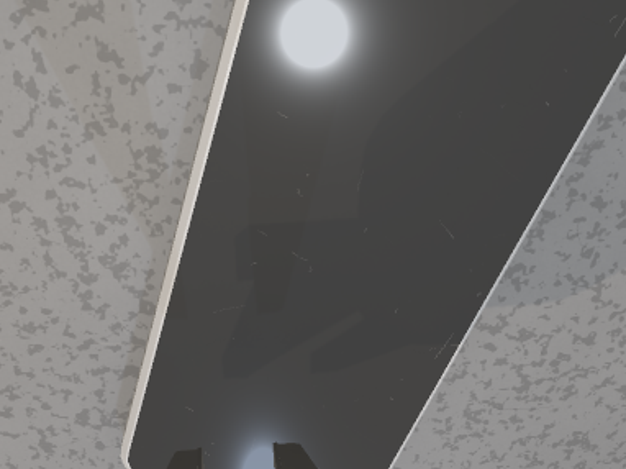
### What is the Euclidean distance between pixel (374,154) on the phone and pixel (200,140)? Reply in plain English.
About 3.3 centimeters, straight-line.

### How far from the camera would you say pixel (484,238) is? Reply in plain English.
Approximately 12.7 centimeters.

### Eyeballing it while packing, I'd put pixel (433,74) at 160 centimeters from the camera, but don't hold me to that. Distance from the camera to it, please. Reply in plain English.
Looks like 10.9 centimeters.

